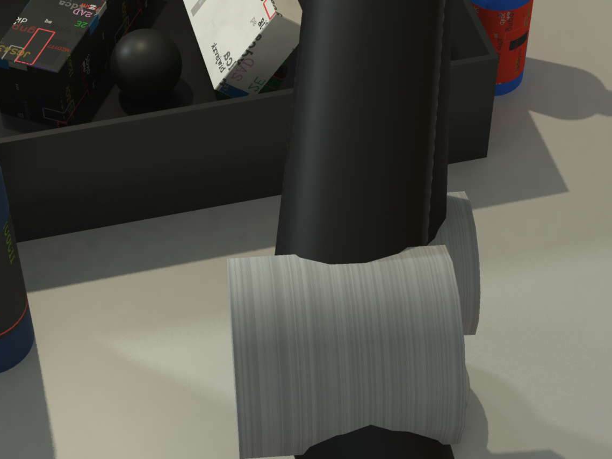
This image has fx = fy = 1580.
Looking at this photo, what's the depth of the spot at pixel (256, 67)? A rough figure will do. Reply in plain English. The spot at pixel (256, 67) sits 135 centimetres from the camera.
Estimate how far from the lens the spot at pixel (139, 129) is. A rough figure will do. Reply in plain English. The depth of the spot at pixel (139, 129) is 130 centimetres.
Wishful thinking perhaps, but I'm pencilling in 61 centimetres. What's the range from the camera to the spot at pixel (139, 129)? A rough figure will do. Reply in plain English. The camera sees the spot at pixel (139, 129) at a depth of 130 centimetres.
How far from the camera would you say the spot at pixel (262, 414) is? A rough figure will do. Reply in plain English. The camera sees the spot at pixel (262, 414) at a depth of 77 centimetres.
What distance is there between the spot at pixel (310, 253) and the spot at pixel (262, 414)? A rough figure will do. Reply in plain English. As the crow flies, the spot at pixel (310, 253) to the spot at pixel (262, 414) is 9 centimetres.
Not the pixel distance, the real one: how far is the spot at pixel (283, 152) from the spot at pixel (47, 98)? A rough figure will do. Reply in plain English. In the real scene, the spot at pixel (283, 152) and the spot at pixel (47, 98) are separated by 23 centimetres, point to point.
